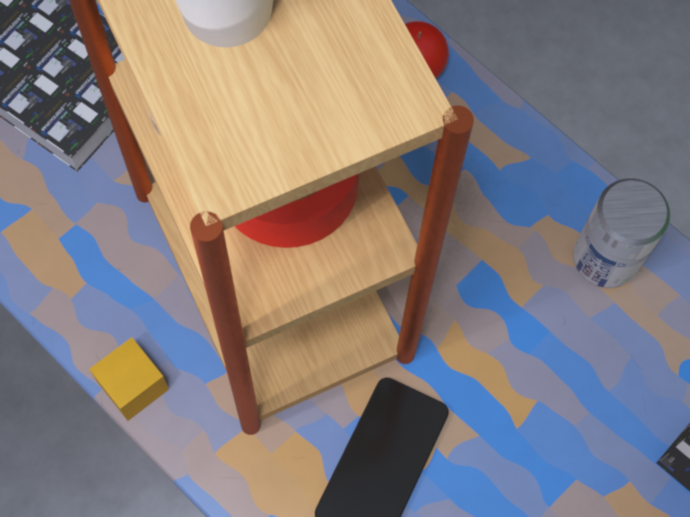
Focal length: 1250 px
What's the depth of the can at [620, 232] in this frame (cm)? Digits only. 112
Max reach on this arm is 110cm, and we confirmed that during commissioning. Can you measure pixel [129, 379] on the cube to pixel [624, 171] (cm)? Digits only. 136
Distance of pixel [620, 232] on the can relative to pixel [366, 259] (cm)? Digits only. 28
